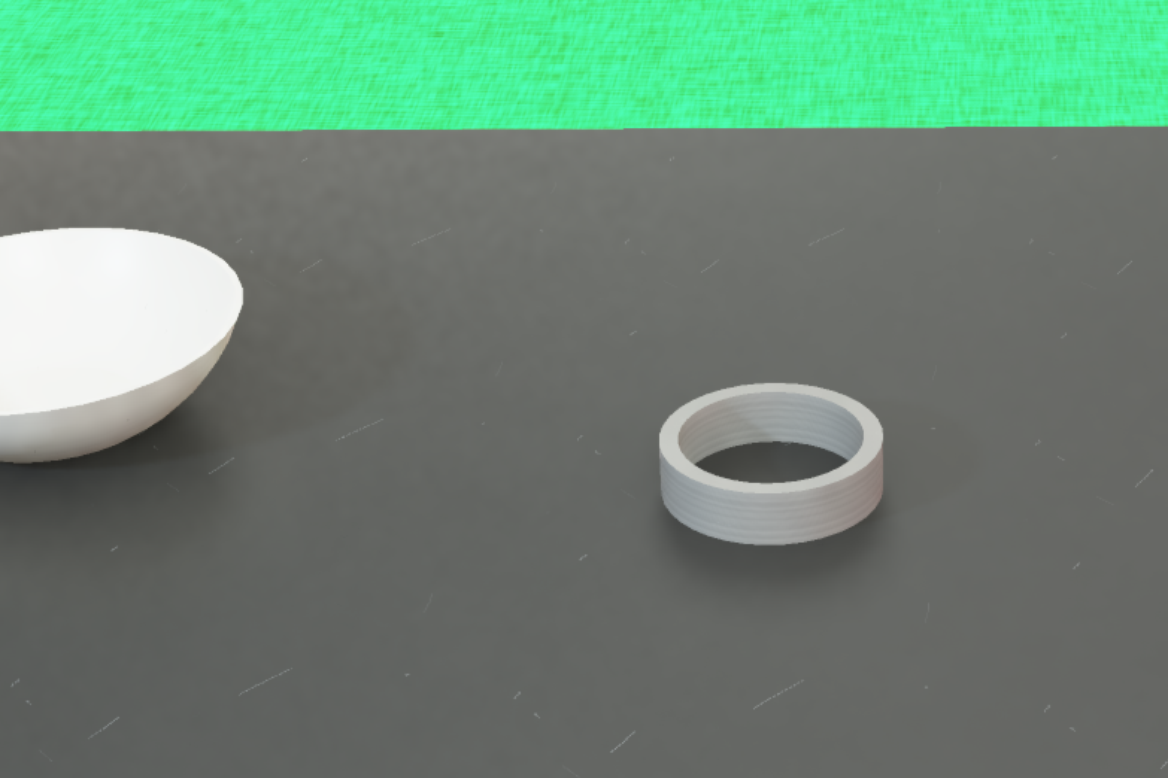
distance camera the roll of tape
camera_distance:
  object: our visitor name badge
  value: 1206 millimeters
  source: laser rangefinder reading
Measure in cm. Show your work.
True size ≈ 8.9 cm
Opposite edges: (660, 464), (882, 464)
Apparent size = 882 - 660 = 222 px
Focal length ≈ 2870 px
Distance = focal length * true size / apparent size = 2870 * 8.9 / 222 = 115.1 cm
